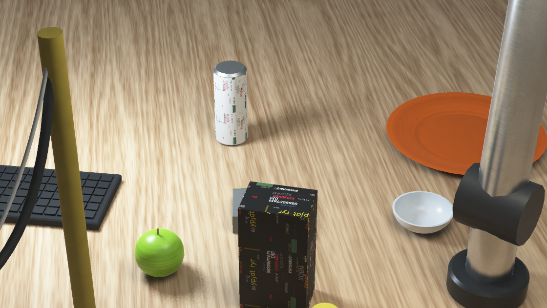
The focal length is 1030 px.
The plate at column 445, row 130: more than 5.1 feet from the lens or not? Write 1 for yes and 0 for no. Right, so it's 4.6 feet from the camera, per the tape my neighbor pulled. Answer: 0
